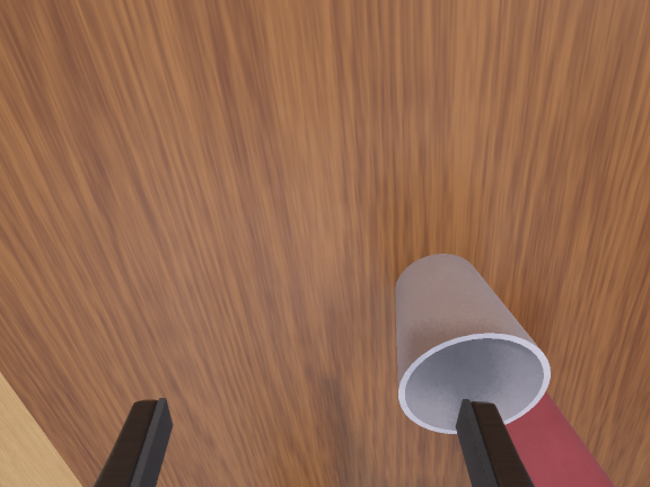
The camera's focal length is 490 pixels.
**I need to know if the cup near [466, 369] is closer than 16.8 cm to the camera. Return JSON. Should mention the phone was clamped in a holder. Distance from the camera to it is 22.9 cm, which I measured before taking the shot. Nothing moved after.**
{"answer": false}

